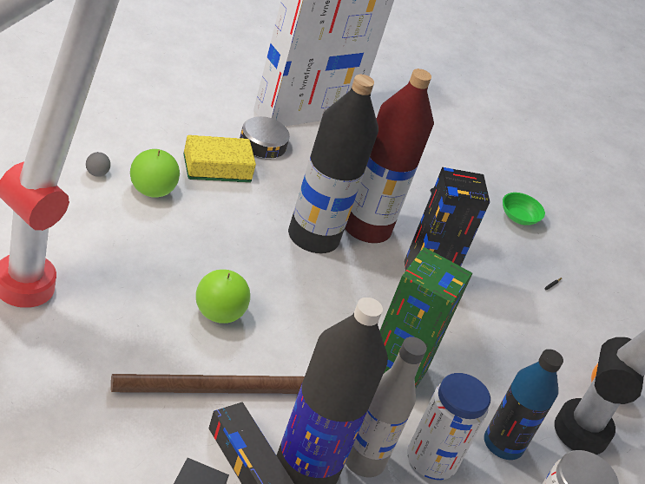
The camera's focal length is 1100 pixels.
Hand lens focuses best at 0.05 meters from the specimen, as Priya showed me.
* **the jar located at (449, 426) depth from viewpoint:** 1.43 meters.
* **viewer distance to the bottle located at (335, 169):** 1.67 meters.
